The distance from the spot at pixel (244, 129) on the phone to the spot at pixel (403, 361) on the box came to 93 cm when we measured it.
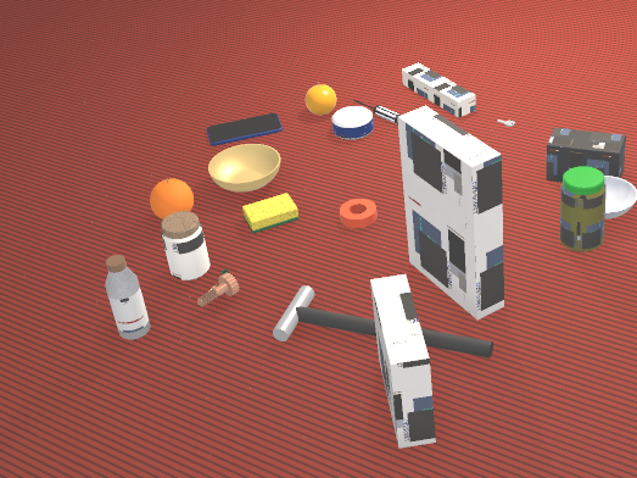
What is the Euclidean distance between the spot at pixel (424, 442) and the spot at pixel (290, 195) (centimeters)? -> Around 66 cm
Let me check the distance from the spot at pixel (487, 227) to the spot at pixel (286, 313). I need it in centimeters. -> Around 34 cm
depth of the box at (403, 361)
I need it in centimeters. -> Around 134 cm
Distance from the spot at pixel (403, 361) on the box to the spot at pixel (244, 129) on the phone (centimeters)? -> 93 cm
